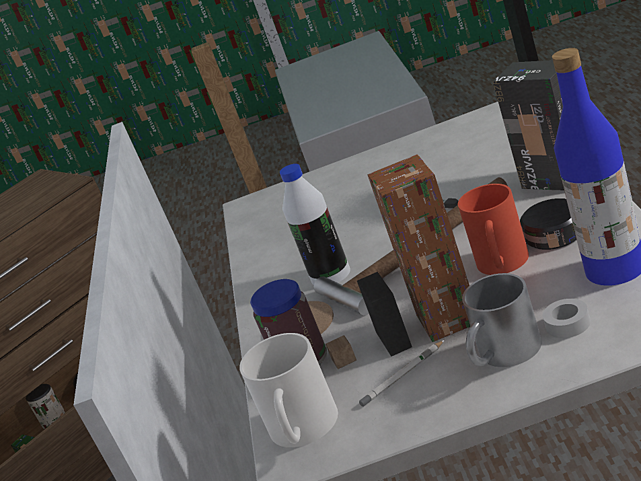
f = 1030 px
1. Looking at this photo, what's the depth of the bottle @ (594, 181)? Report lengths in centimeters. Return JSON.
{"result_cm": 122}
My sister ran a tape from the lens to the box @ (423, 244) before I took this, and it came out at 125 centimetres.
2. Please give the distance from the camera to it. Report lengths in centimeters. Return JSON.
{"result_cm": 125}
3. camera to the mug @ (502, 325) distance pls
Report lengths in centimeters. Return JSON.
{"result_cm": 119.1}
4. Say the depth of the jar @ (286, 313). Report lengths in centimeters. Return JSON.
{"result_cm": 129.9}
